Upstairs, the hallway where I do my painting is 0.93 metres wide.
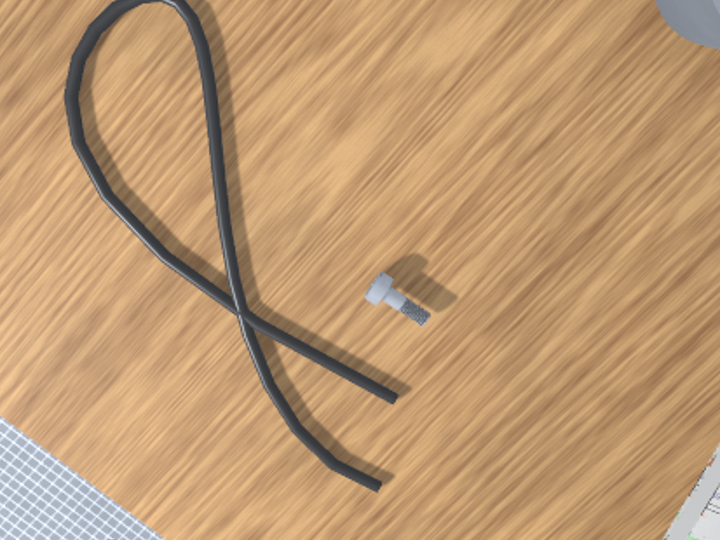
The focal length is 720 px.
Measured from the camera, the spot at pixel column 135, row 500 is 0.391 metres away.
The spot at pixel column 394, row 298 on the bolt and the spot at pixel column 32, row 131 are 0.182 metres apart.
